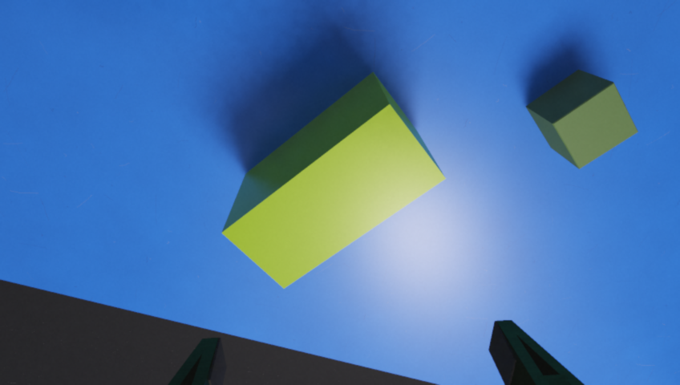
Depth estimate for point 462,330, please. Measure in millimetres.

Estimated at 343mm.

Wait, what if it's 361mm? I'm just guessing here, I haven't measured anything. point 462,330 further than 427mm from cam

No.

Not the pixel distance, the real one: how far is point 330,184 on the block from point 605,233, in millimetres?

225mm or so.

